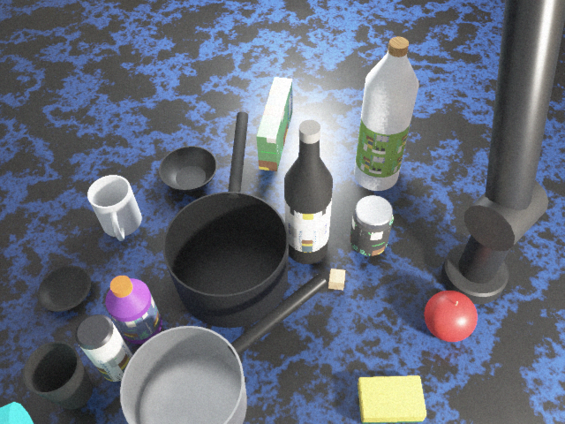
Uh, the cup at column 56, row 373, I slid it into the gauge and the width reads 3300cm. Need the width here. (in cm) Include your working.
3300cm can't be right, so I'll go by the picture.
Distance from the camera ≈ 80.2 cm
Endpoints: (29, 357), (92, 388)
Size in the image = √((92 - 29)² + (388 - 357)²) = 70 px
Focal length ≈ 550 px
Physical size = distance from the camera × size in the image / focal length = 80.2 × 70 / 550 = 10.2 cm
